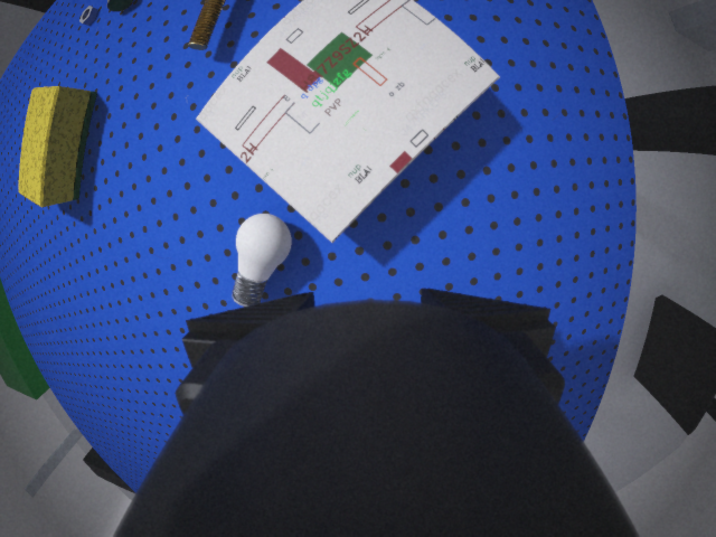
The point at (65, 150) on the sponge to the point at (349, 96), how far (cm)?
Close to 20.6 cm.

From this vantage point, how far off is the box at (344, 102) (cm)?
I'd estimate 10.1 cm.

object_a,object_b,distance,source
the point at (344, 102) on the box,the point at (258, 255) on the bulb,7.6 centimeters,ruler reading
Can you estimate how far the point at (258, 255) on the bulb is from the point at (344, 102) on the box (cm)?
According to the information above, 7.6 cm.

